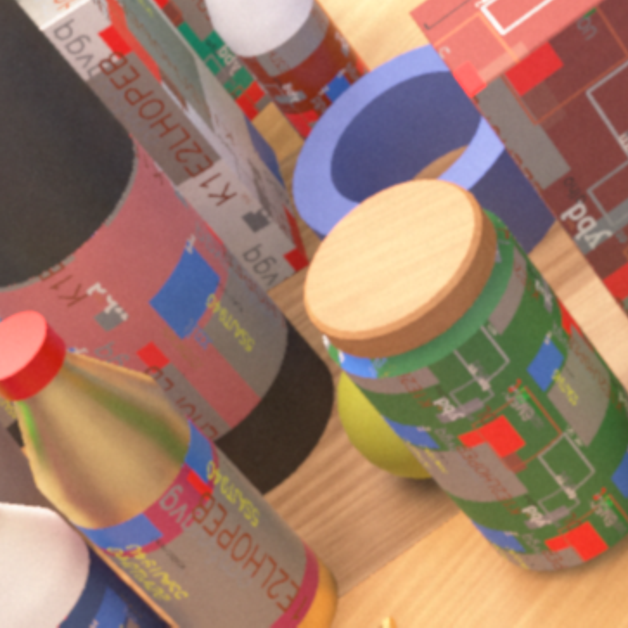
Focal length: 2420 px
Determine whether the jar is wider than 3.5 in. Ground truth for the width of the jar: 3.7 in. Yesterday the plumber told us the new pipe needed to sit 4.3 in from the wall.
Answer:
yes
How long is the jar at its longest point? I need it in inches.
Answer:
7.8
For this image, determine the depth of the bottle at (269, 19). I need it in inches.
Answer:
52.7
